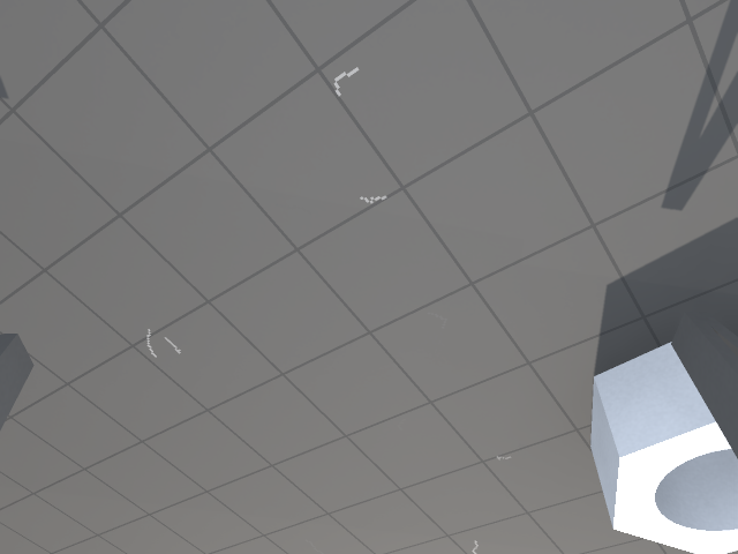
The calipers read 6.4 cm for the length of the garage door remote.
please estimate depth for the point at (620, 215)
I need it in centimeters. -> 9.7 cm
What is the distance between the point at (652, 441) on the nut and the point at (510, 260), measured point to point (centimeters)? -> 4 cm
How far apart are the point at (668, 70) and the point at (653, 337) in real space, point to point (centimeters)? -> 5.2 cm
